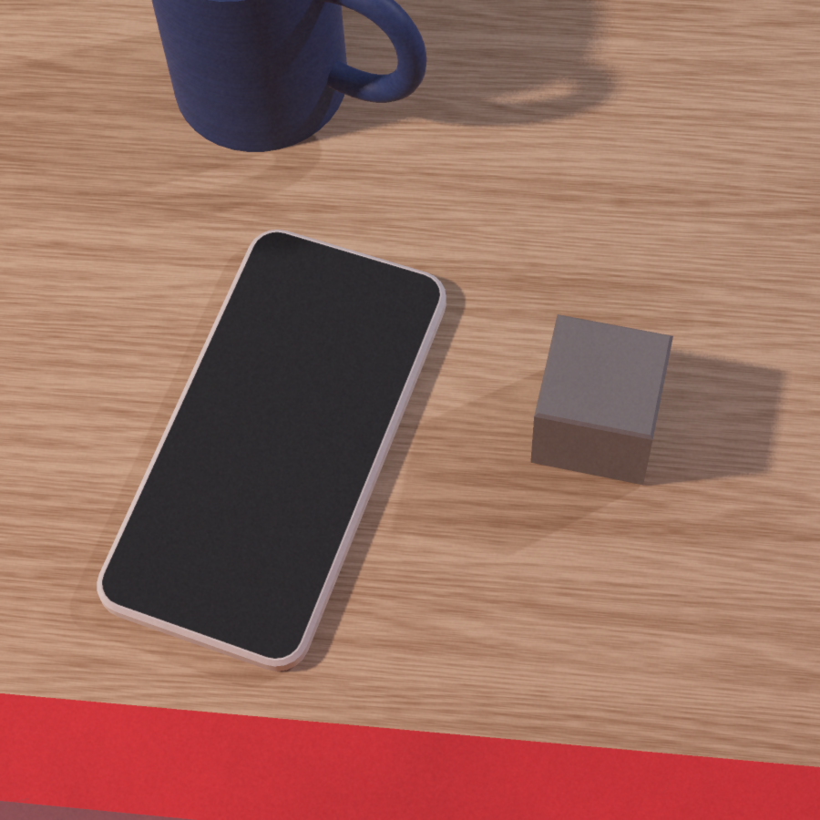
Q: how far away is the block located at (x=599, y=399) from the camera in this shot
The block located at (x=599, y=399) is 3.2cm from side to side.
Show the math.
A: True size ≈ 3.2 cm (as stated)
Opposite edges: (541, 387), (658, 410)
Apparent size = √((658 - 541)² + (410 - 387)²) = 119 px
Focal length ≈ 1870 px
Depth = focal length × true size / apparent size = 1870 × 3.2 / 119 = 50.3 cm
